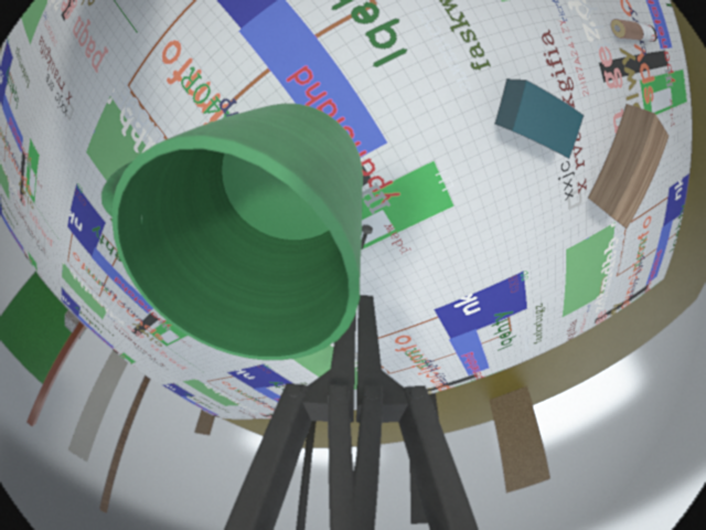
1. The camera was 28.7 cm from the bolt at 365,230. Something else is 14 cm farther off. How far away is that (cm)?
42.7 cm
